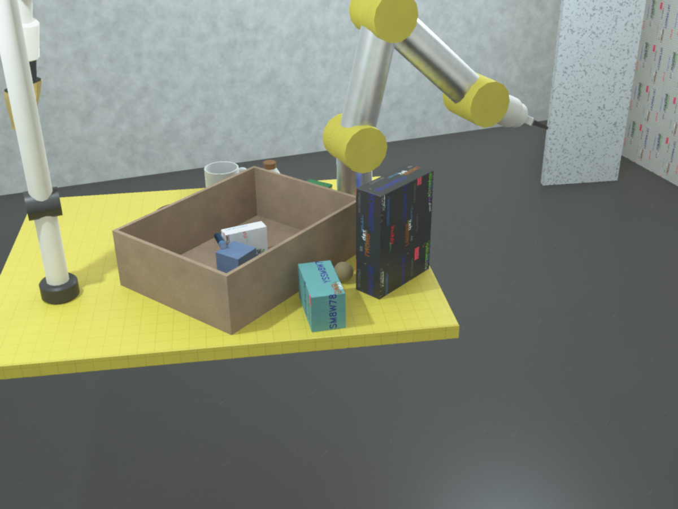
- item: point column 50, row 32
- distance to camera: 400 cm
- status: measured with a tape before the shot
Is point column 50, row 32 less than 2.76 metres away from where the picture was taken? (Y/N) N
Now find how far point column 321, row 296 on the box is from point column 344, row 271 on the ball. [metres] 0.17
